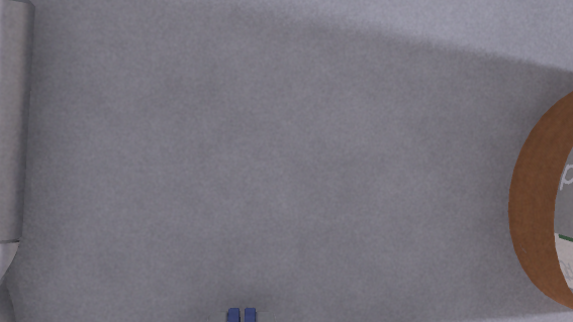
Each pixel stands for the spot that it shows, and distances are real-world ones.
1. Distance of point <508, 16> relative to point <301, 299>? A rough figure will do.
8 centimeters.
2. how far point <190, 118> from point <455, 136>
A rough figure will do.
6 centimeters.
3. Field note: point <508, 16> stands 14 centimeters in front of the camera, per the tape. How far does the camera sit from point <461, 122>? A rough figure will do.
14 centimeters.
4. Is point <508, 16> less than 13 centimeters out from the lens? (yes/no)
No.
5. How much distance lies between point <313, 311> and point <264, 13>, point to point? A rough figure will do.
6 centimeters.
